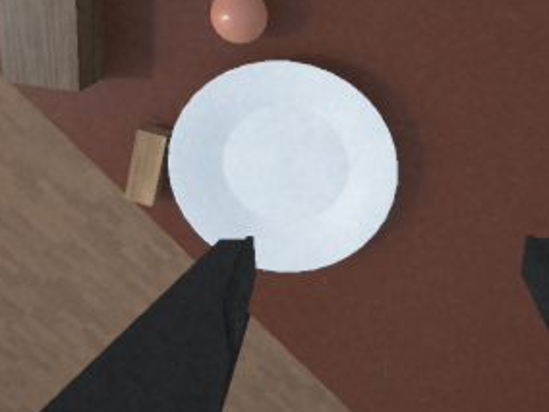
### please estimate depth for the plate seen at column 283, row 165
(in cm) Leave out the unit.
48.8

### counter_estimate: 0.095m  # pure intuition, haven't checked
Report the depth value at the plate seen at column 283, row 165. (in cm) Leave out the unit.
48.8

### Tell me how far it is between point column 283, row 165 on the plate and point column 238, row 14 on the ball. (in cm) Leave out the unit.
14.3

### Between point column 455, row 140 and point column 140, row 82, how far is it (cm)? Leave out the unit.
27.5

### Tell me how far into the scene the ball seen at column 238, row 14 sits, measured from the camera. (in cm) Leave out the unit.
39.6

